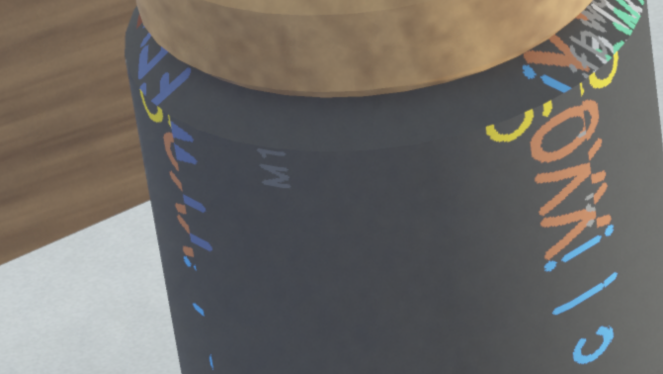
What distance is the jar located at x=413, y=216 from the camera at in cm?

60.3

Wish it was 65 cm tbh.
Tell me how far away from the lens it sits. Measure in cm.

60.3

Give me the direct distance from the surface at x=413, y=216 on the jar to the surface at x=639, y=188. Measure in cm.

3.6

